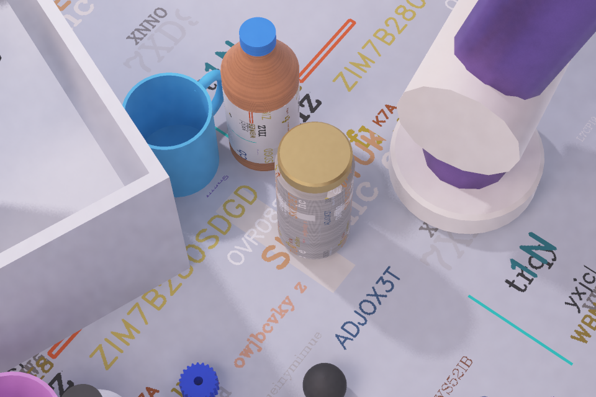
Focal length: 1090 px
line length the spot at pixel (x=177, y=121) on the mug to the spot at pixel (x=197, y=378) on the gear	25.7 cm.
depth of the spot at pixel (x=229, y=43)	108.6 cm.
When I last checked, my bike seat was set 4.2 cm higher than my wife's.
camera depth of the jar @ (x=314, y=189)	85.7 cm.
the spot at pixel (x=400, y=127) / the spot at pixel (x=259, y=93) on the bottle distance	15.8 cm.
